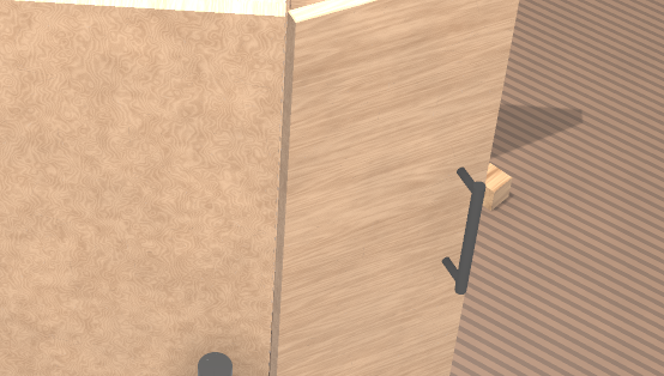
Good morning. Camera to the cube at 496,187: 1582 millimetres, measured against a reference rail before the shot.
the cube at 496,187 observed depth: 1582 millimetres.
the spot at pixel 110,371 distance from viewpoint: 1295 millimetres.
